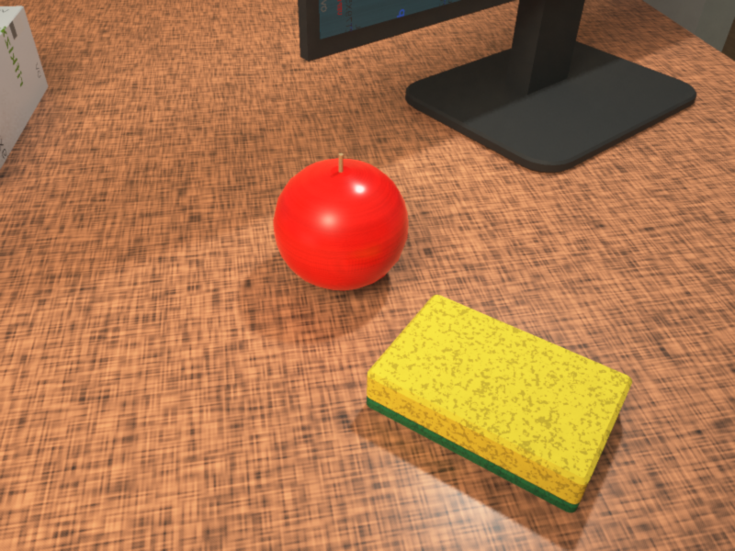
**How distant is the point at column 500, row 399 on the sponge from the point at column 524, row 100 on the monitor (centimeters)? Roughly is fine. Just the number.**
34

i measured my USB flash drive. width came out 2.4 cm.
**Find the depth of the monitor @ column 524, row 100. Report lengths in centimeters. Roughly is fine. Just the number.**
56

